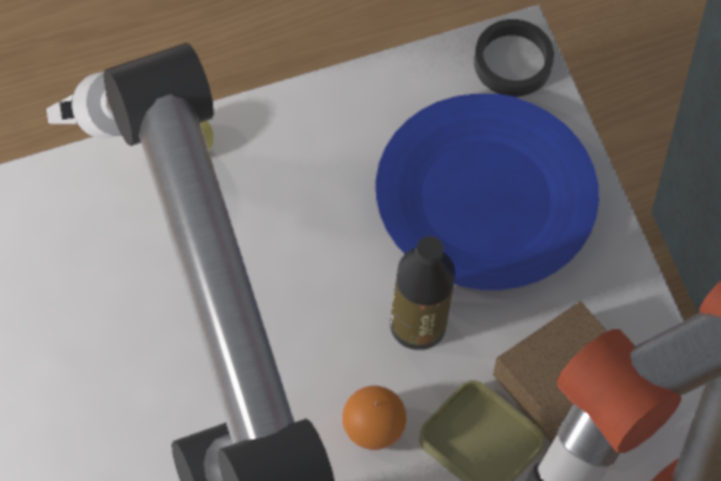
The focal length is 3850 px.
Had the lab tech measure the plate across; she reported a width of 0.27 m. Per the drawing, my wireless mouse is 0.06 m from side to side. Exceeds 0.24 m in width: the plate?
Yes.

